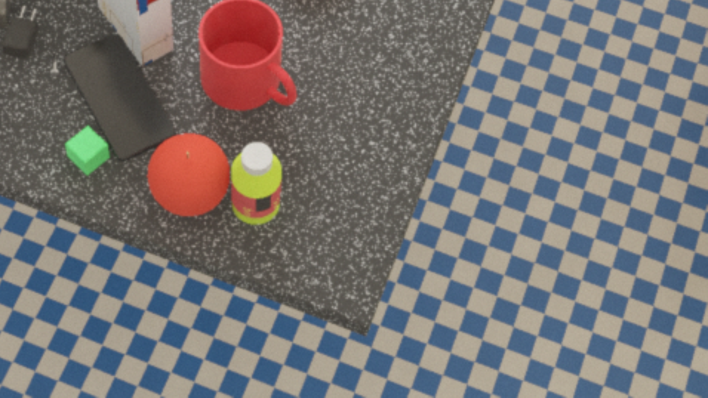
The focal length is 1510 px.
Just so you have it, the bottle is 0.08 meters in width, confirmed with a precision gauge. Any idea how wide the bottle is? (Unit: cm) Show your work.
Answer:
Actual size ~ 8.0 cm (your figure)
There's nothing to calculate: the width is 8.0 cm.
